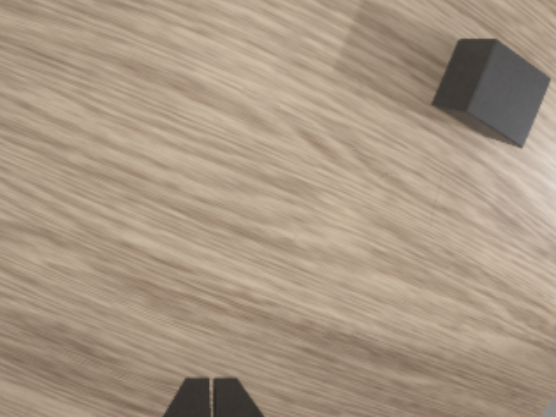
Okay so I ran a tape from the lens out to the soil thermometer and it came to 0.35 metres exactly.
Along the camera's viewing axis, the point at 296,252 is 0.23 metres out.
